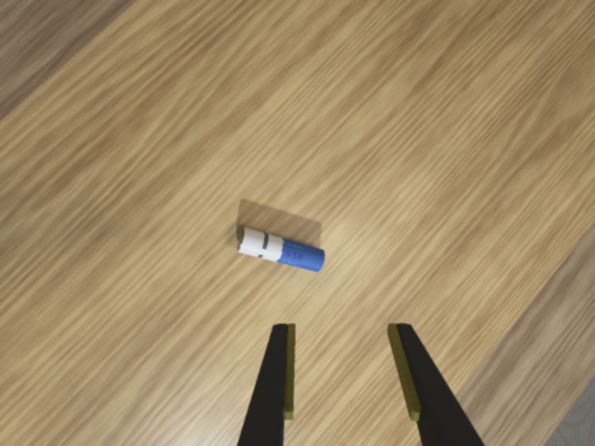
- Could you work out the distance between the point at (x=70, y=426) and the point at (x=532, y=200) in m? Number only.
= 0.333
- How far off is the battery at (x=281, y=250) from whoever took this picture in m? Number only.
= 0.199
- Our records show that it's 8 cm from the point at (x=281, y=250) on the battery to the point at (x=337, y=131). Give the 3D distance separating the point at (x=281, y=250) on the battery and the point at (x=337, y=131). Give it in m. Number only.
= 0.08
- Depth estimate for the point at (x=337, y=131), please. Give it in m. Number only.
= 0.215
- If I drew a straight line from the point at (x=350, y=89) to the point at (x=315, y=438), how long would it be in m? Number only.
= 0.225
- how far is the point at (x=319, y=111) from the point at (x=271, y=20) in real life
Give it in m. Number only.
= 0.056
